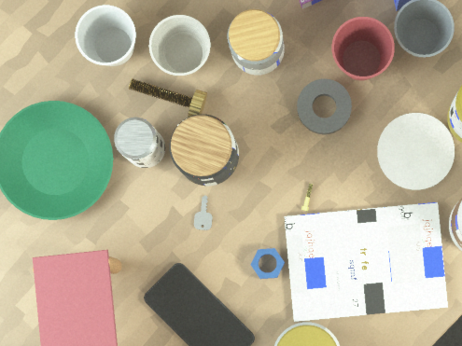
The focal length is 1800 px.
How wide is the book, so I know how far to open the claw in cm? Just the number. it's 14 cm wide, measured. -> 14
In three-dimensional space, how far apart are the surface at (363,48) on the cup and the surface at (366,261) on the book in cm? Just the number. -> 29
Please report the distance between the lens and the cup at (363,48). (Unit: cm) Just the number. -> 242
